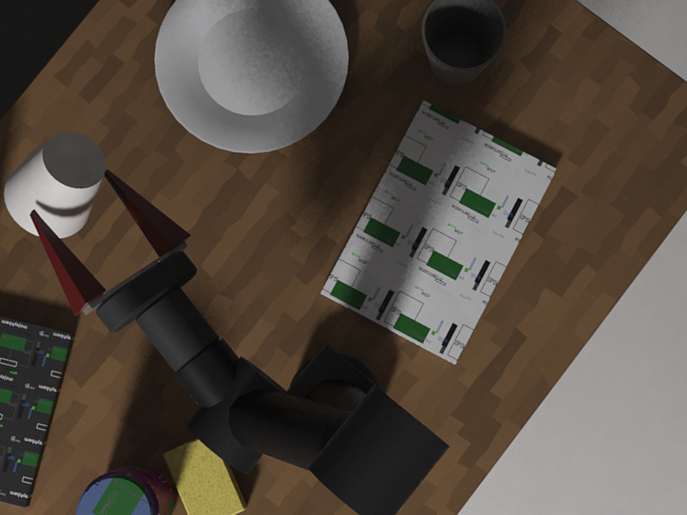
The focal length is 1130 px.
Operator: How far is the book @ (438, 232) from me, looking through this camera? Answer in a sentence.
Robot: The camera sees the book @ (438, 232) at a depth of 124.6 centimeters.
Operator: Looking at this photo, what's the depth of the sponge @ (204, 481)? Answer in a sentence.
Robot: The distance between the lens and the sponge @ (204, 481) is 120.8 centimeters.
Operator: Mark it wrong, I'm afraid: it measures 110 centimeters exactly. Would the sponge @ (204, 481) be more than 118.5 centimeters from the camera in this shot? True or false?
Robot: False
